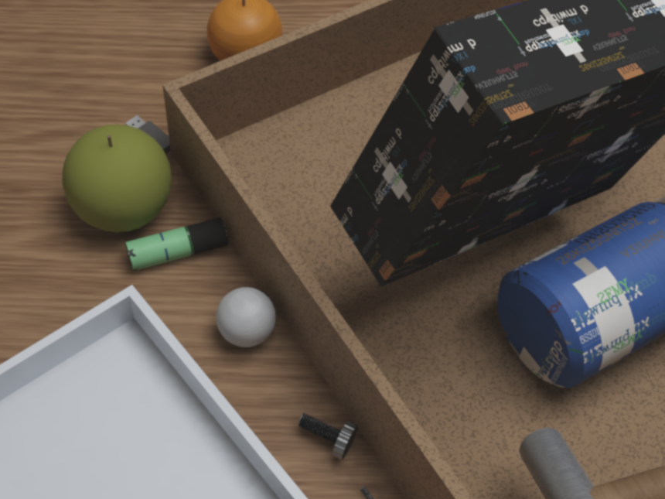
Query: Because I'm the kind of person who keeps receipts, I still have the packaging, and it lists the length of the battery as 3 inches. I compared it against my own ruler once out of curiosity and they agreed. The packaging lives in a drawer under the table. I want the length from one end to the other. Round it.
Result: 3 inches
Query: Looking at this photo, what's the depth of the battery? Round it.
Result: 31 inches
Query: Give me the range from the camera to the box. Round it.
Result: 21 inches
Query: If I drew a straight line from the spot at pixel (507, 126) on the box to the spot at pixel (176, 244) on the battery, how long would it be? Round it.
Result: 13 inches
